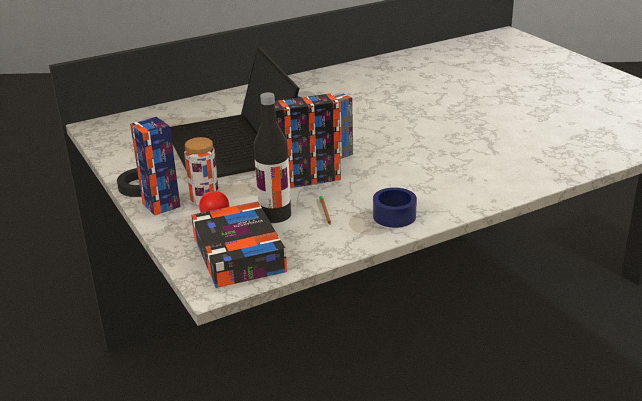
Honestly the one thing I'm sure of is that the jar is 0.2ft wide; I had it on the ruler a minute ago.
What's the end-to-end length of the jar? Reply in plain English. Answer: Along its longest axis, the jar measures 0.4ft.
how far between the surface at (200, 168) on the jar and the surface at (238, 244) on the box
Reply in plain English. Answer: The straight-line distance between the surface at (200, 168) on the jar and the surface at (238, 244) on the box is 0.8ft.
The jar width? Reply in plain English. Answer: For the jar, the width is 0.2ft.
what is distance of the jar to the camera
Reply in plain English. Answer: The depth of the jar is 5.5ft.
